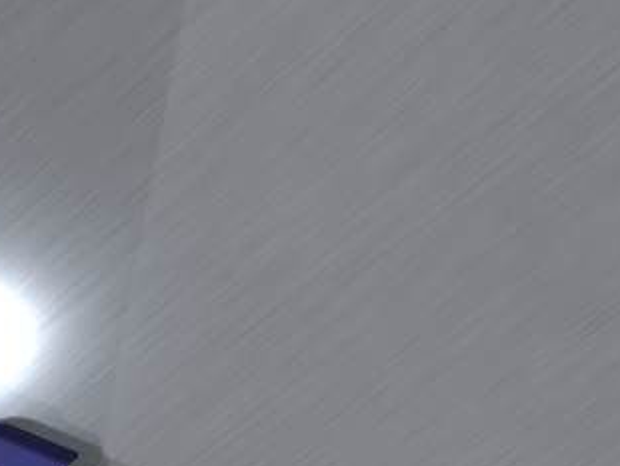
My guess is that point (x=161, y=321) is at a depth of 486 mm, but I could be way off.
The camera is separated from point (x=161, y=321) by 230 mm.
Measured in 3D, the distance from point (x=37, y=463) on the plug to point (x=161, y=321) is 71 mm.
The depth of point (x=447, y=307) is 220 mm.
